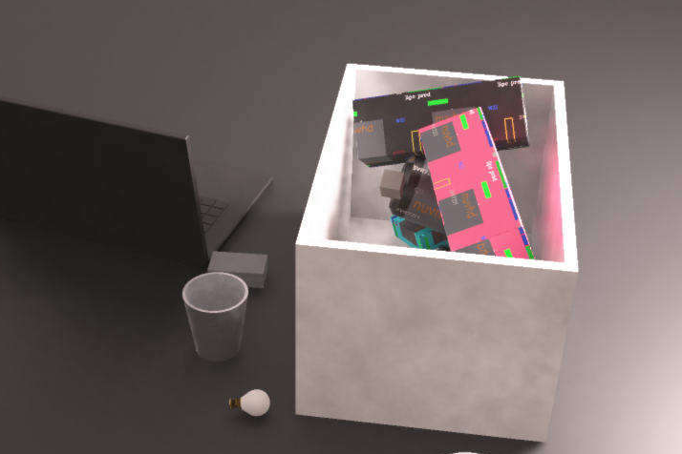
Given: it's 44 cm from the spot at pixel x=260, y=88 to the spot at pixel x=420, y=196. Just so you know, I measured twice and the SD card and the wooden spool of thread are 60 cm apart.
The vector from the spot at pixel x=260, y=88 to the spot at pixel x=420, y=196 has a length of 44 cm.
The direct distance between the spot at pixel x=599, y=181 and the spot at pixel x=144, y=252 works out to 47 cm.
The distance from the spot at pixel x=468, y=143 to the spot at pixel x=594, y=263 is 24 cm.
